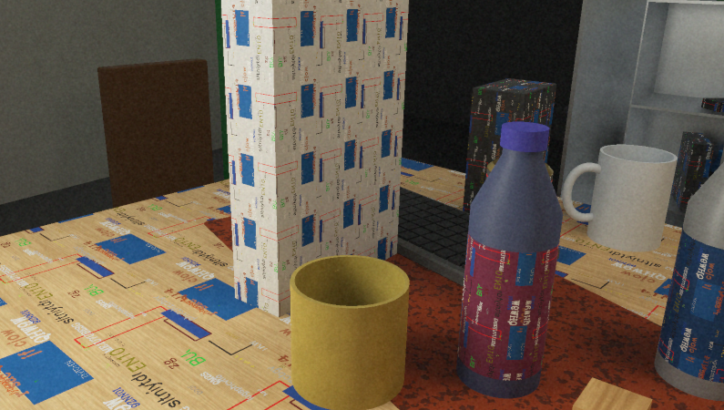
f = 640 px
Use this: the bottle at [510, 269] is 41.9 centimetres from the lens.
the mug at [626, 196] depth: 68.9 centimetres
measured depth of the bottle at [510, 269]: 41.9 centimetres
